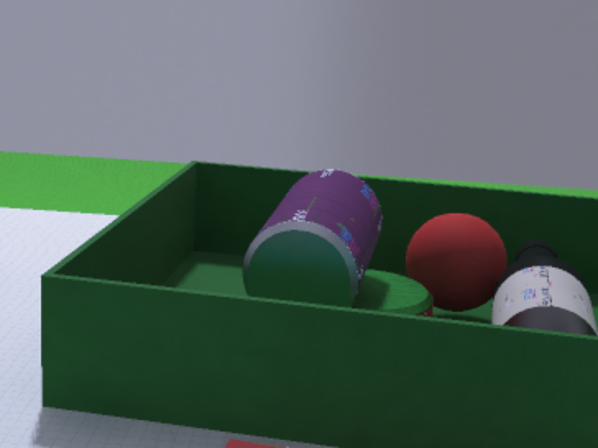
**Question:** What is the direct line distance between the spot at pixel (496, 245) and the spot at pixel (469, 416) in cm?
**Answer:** About 19 cm

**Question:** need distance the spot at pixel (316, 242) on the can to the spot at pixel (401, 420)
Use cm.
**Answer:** About 10.9 cm

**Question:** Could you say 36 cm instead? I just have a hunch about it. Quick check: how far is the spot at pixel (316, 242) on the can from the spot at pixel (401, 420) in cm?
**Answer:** About 10.9 cm

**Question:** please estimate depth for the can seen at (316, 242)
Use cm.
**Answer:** About 60.1 cm

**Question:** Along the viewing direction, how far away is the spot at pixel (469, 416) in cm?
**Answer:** About 54.9 cm

